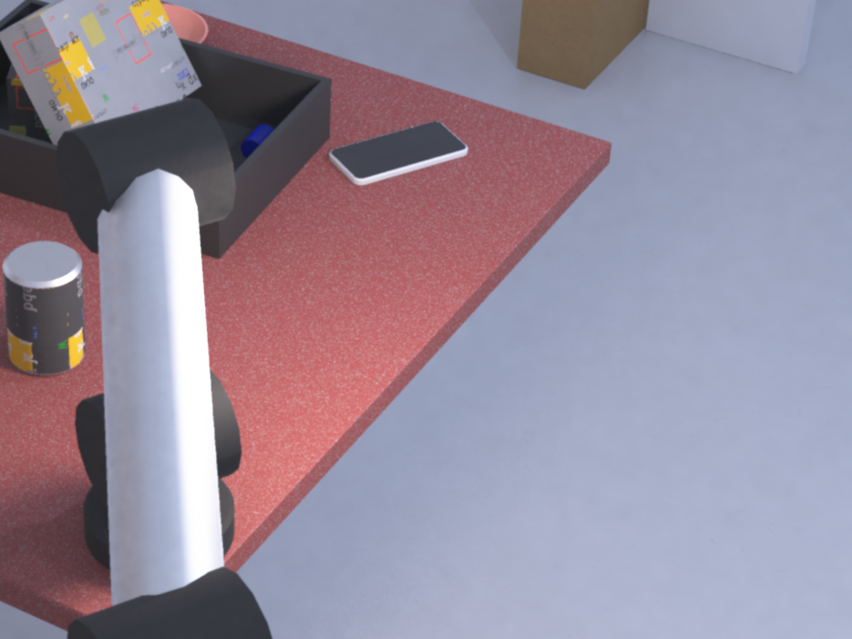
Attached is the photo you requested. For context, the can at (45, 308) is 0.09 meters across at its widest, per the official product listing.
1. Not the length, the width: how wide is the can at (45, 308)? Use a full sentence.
In reality, the can at (45, 308) is 0.09 meters wide.
